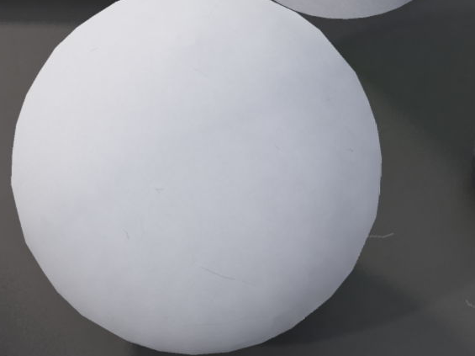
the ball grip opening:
2.5 inches
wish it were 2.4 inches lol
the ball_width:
2.5 inches
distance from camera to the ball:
11 inches
